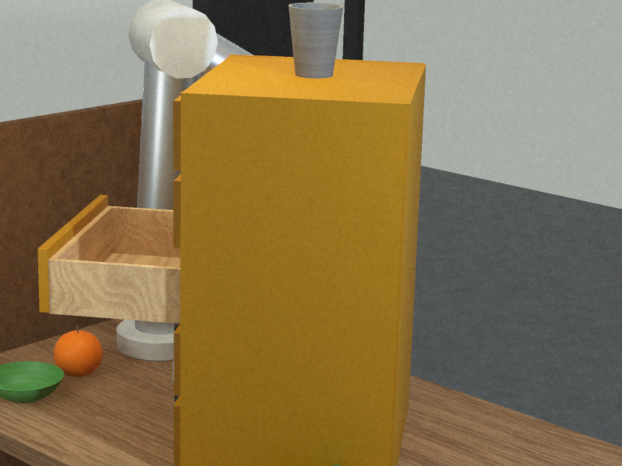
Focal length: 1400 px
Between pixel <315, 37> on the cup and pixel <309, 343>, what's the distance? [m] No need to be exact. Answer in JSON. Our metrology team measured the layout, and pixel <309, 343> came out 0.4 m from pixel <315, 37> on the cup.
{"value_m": 0.4}
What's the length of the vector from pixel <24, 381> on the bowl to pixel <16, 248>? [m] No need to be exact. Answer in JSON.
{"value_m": 0.3}
